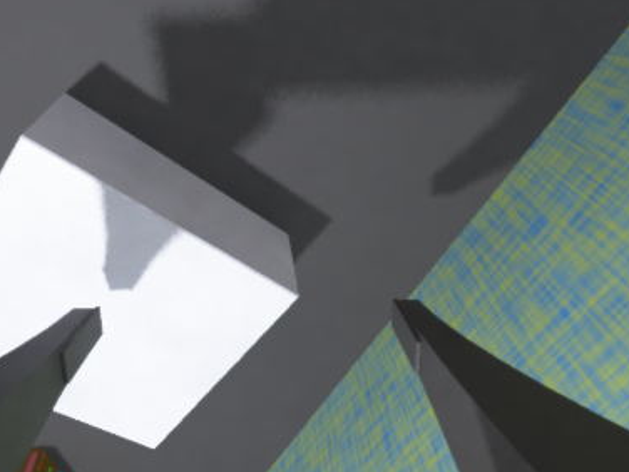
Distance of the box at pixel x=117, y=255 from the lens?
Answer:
18.2 cm
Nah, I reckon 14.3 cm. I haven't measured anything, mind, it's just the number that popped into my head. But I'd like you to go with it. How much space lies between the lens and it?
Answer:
18.2 cm
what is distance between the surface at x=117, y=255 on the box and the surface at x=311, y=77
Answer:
10.3 cm
